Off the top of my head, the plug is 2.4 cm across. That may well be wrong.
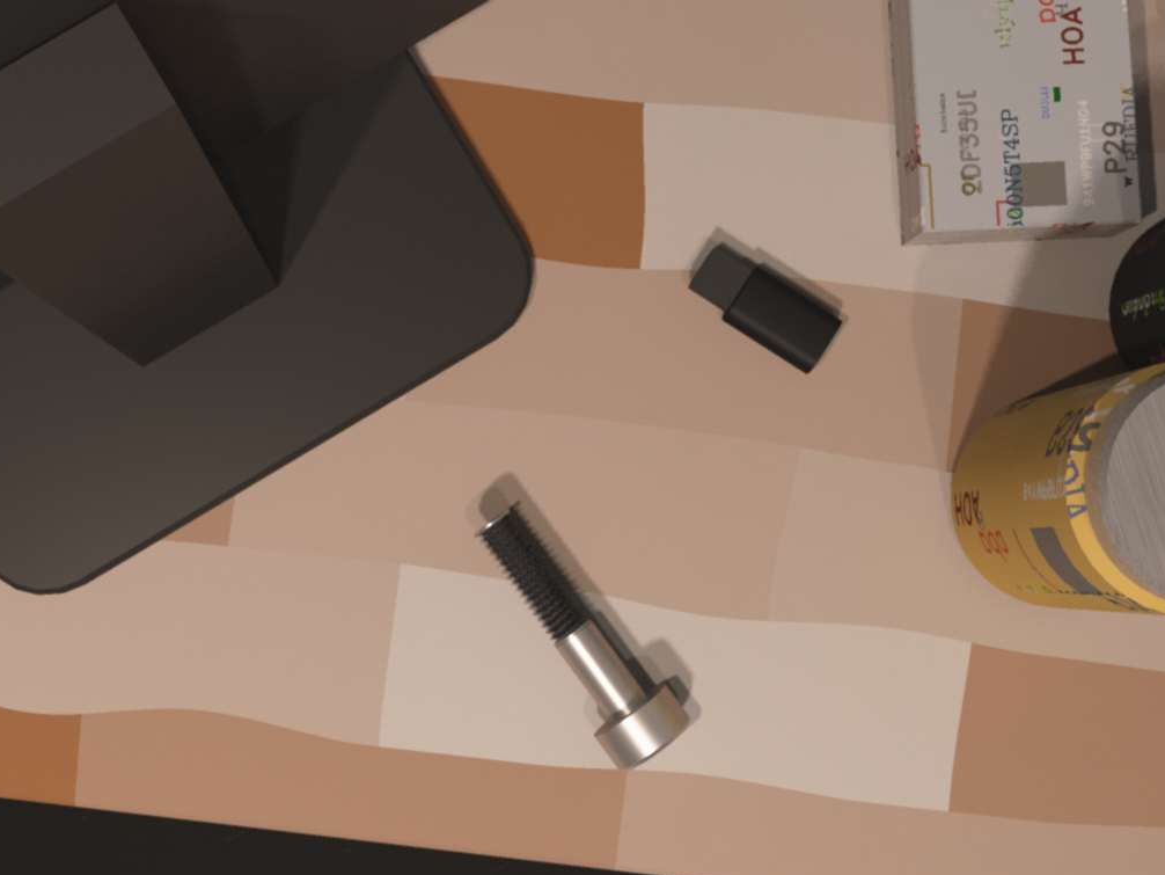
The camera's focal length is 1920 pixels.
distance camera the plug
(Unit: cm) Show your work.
True size ≈ 2.2 cm
Opposite edges: (746, 334), (780, 281)
Size in the image = sqrt((780 - 746)^2 + (334 - 281)^2) = 63 px
Depth = focal length * true size / size in the image = 1920 * 2.2 / 63 = 67.0 cm
